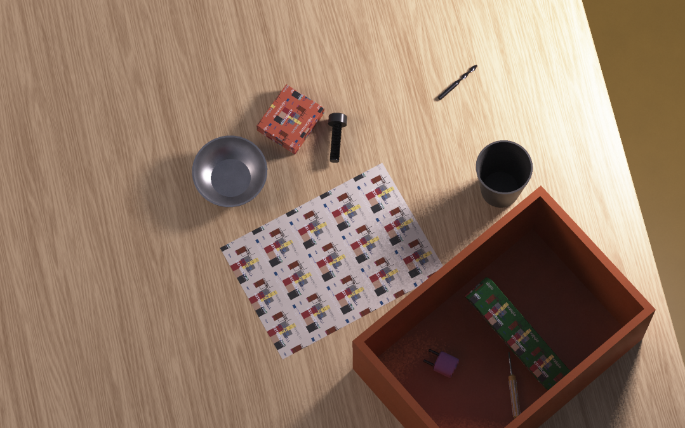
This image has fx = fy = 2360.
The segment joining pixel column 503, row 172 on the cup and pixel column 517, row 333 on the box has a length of 1 foot.
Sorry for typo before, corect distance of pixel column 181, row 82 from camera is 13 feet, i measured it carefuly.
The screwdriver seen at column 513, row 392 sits 12 feet from the camera.
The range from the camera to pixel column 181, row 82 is 13 feet.
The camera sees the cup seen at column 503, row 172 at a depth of 13 feet.
